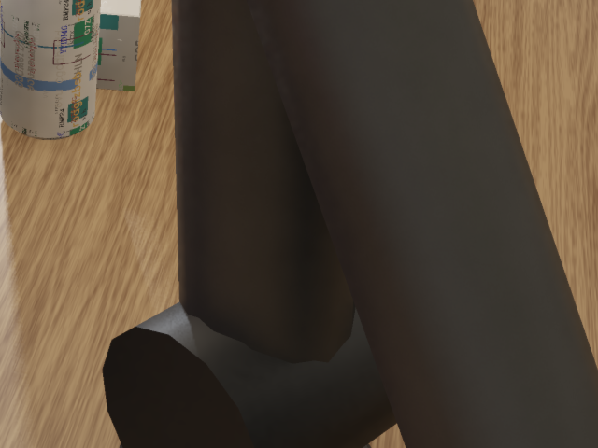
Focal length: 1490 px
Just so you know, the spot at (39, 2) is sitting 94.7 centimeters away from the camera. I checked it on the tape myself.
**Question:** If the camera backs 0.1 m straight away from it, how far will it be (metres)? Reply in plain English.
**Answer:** That would be 1.047 m.

